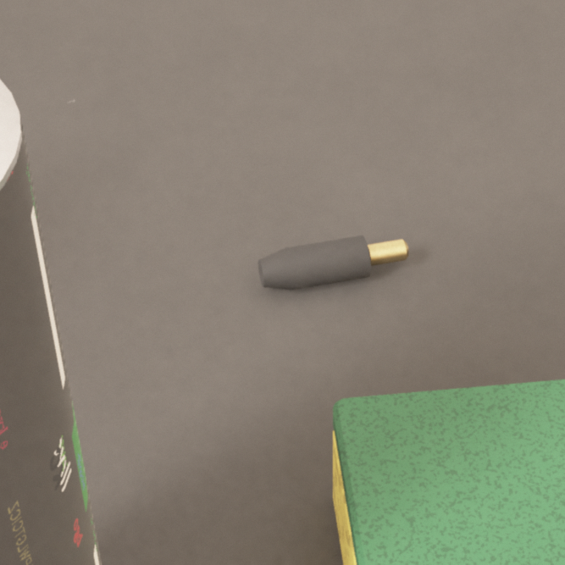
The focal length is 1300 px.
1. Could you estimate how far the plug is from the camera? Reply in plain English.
About 32.3 centimeters from the camera.
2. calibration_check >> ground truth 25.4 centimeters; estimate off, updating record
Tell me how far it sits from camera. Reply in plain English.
That's 25.4 centimeters.
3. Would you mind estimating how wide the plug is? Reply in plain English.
0.8 centimeters
